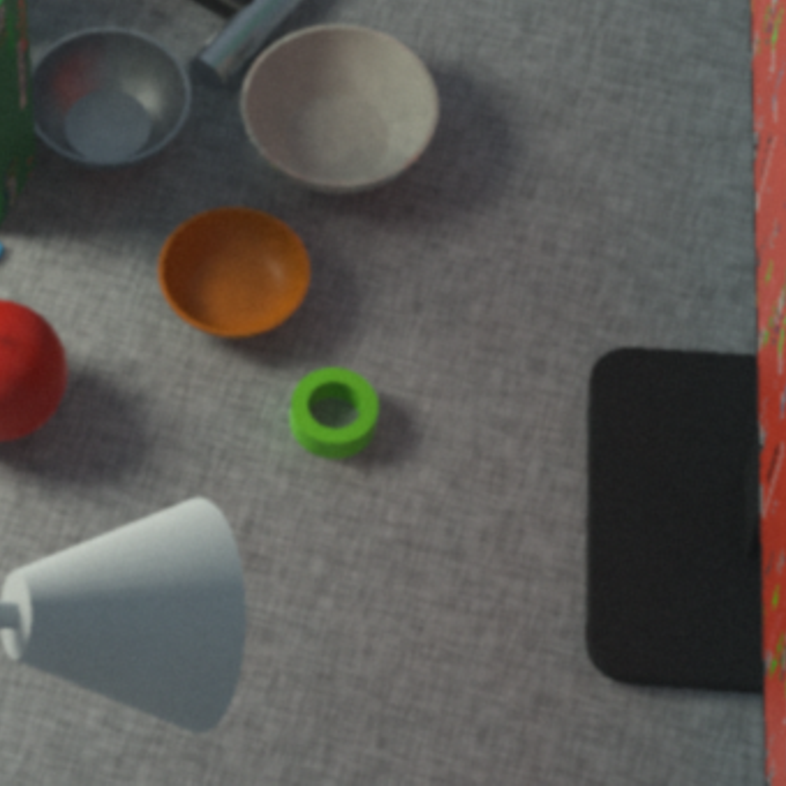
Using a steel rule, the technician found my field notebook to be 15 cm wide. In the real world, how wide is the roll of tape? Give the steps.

Distance ≈ 208.1 cm
Opposite edges: (292, 412), (375, 412)
Span in the image = 375 - 292 = 83 px
Focal length ≈ 3540 px
True span = distance * span in the image / focal length = 208.1 * 83 / 3540 = 4.9 cm
